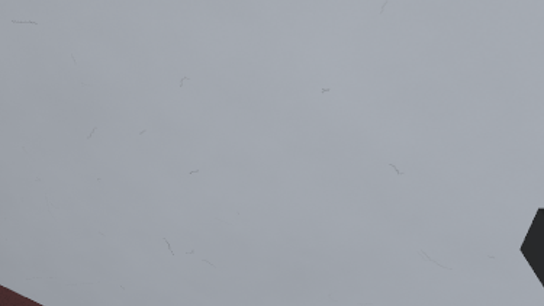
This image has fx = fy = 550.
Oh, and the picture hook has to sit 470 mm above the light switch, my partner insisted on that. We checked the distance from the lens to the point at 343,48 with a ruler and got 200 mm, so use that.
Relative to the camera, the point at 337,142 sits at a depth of 231 mm.
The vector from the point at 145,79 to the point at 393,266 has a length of 149 mm.
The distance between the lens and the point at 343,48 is 200 mm.
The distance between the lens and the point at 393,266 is 278 mm.
